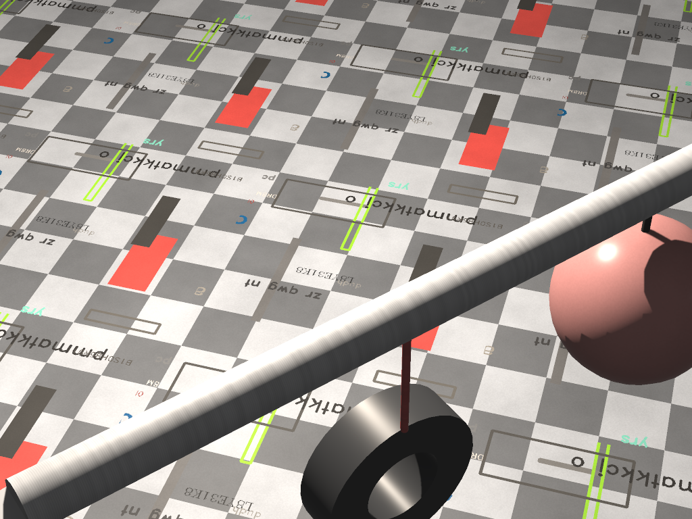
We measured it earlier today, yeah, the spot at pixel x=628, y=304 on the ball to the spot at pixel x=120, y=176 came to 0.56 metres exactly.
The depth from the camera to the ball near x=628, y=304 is 0.533 metres.
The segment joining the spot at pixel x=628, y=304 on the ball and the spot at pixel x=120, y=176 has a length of 0.56 metres.
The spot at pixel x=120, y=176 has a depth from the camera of 0.995 metres.
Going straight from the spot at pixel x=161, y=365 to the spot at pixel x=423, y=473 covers 0.319 metres.
